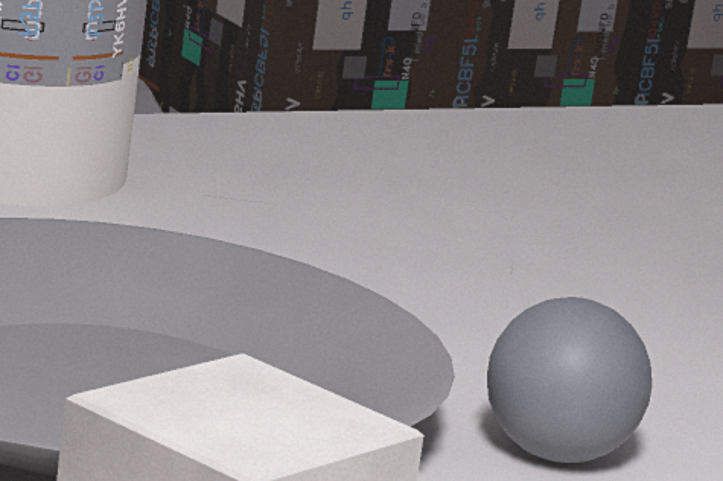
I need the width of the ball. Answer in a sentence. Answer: Width-wise, the ball comes in at 4cm.
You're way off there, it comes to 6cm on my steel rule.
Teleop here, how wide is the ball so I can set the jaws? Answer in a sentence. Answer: The true width of the ball is 6cm.
